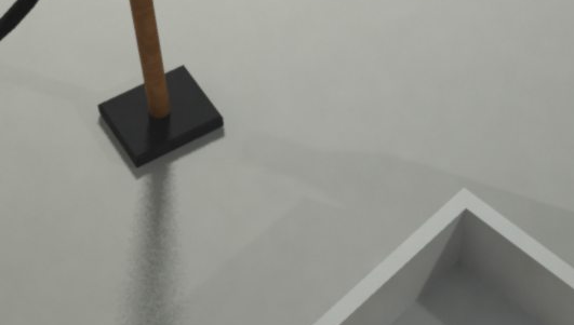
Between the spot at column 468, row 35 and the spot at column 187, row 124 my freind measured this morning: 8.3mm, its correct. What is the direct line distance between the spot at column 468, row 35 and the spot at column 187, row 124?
Roughly 265mm. The 8.3mm figure must have the wrong number or unit.

